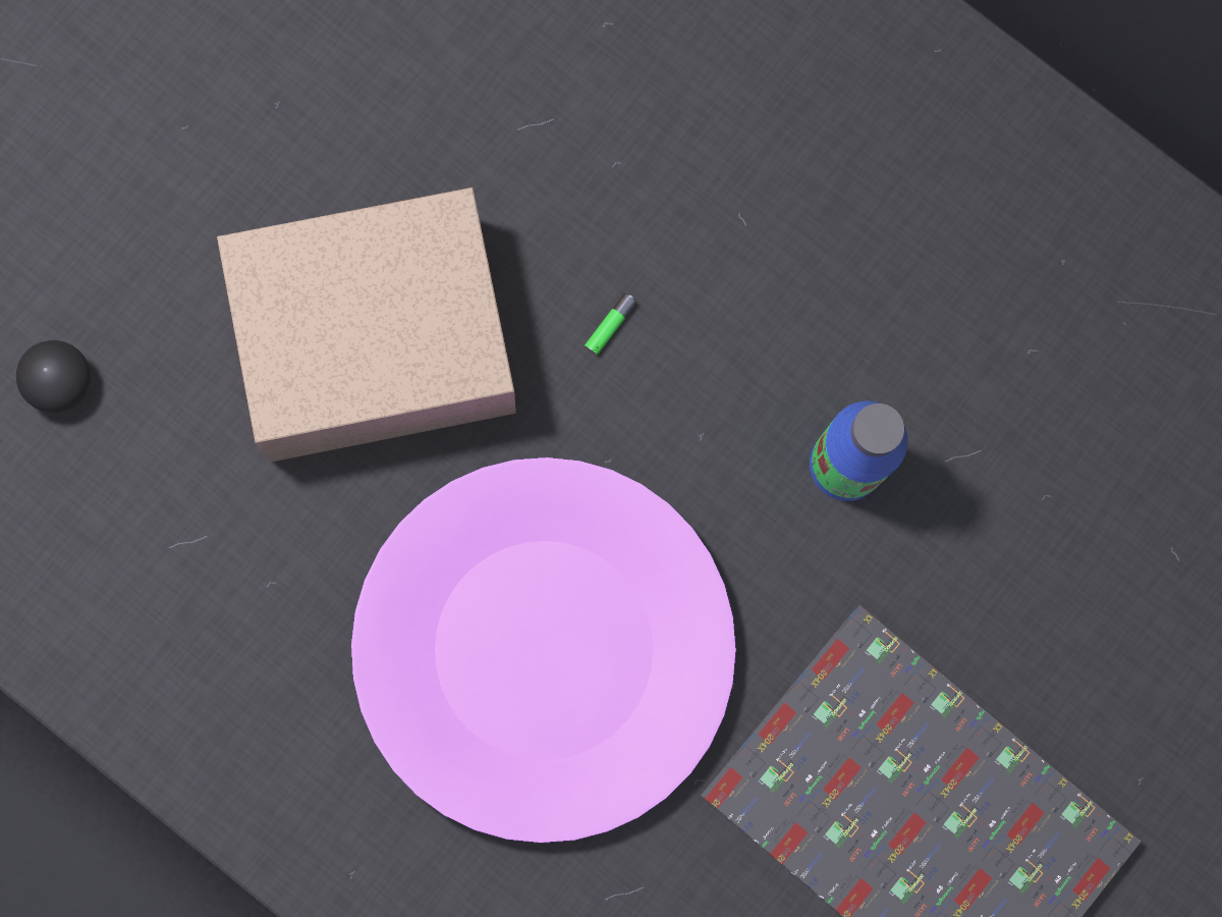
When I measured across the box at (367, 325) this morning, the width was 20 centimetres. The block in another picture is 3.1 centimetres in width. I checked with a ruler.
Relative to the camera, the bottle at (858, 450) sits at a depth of 162 centimetres.
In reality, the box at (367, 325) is 20 centimetres wide.
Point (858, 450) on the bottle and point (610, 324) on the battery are 26 centimetres apart.
